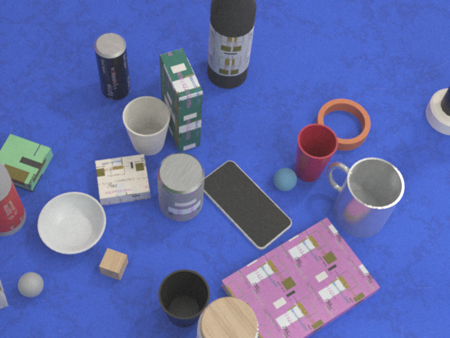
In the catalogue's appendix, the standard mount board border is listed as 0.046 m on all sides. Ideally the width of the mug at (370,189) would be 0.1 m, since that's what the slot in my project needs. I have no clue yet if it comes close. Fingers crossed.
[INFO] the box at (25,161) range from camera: 1.2 m
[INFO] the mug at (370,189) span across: 0.11 m
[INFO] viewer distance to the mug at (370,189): 1.23 m
